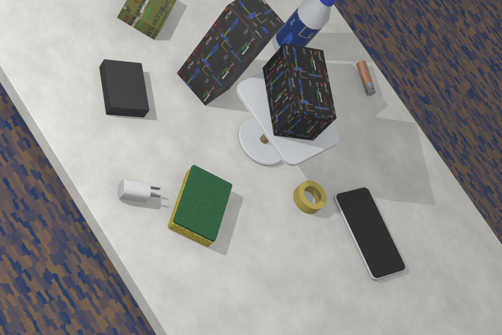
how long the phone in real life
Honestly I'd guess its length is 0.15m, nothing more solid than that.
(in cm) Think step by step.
Distance: about 167.3 cm
Edges: (349, 190), (389, 276)
Apparent span = sqrt((389 - 349)^2 + (276 - 190)^2) = 95 px
Focal length: about 1010 px
Actual span = distance * apparent span / focal length = 167.3 * 95 / 1010 = 15.7 cm
